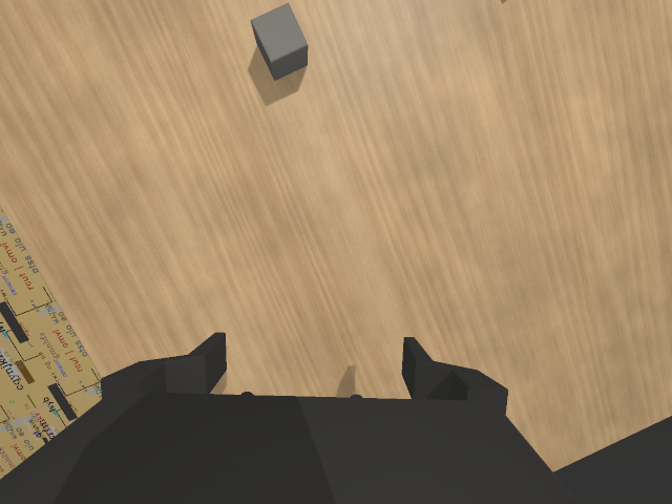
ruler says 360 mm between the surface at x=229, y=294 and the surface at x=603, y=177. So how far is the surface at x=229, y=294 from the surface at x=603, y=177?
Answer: 360 mm
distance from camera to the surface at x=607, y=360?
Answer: 295 mm
